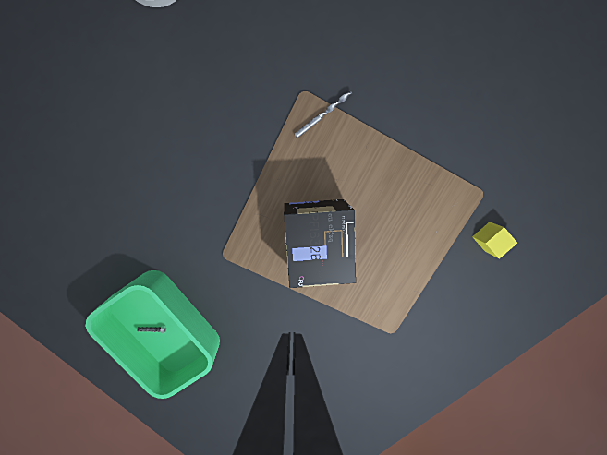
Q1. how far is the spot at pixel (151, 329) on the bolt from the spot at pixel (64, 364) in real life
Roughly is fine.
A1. Roughly 113 cm.

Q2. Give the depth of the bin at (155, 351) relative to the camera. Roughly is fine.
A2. Roughly 52 cm.

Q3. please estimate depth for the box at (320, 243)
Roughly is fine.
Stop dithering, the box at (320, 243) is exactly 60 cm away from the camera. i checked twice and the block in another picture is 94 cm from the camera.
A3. 60 cm.

